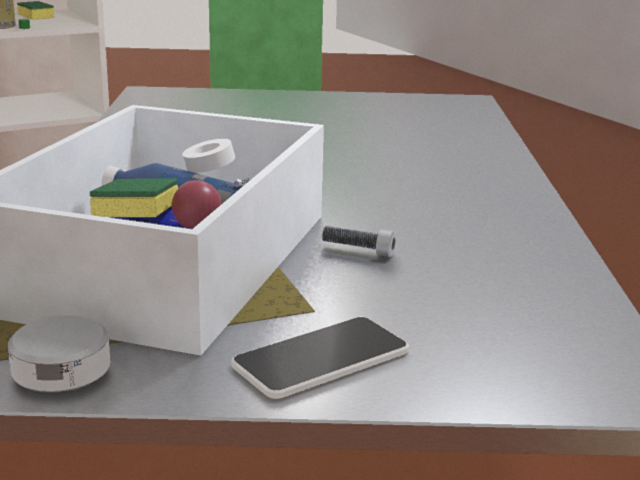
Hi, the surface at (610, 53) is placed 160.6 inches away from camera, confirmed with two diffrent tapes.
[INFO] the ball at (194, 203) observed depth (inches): 37.3
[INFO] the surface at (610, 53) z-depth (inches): 160.6
